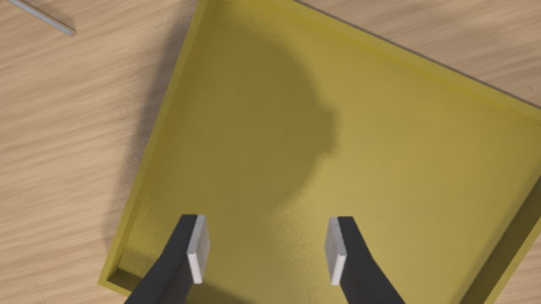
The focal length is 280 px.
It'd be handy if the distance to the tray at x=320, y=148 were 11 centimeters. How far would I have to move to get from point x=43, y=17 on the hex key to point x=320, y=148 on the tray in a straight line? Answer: About 17 centimeters.
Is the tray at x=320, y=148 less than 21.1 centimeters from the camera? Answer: Yes.
